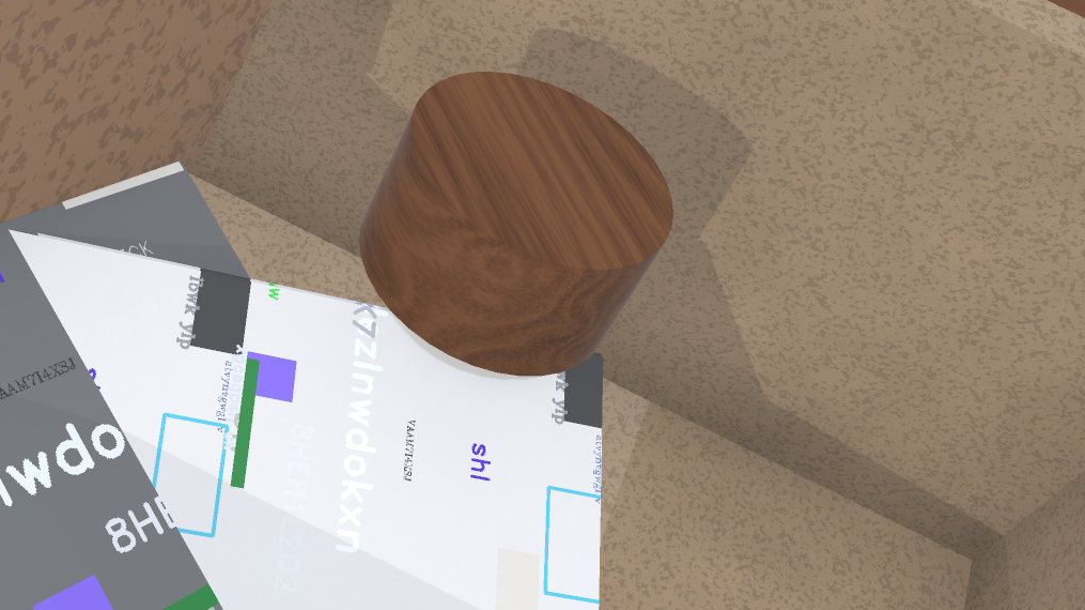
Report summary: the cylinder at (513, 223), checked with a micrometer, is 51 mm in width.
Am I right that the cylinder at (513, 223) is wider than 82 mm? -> No
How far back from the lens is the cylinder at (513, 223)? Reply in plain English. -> The depth is 296 mm.
